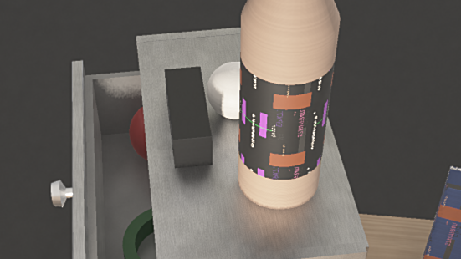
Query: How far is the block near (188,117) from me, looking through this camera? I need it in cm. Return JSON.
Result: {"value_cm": 75.1}
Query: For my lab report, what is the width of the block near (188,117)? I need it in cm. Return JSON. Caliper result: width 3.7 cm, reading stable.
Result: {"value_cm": 3.7}
